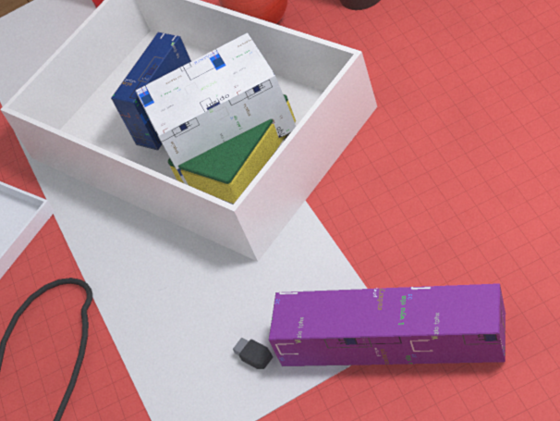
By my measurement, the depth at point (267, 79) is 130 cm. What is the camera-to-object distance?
130 cm
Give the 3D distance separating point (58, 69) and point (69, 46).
3.2 cm
